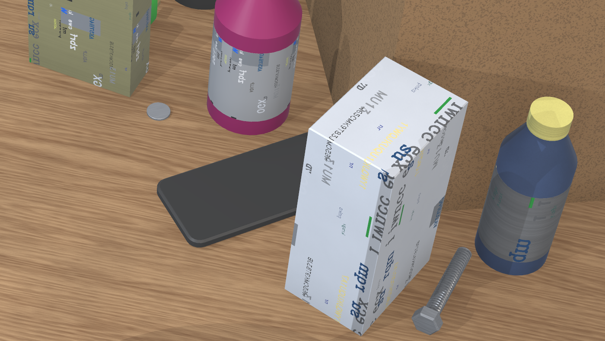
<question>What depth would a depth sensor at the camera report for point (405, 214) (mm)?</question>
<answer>Depth: 1081 mm.</answer>
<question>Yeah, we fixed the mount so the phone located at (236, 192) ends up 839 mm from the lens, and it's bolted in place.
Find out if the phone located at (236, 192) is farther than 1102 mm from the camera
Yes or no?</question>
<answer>no</answer>
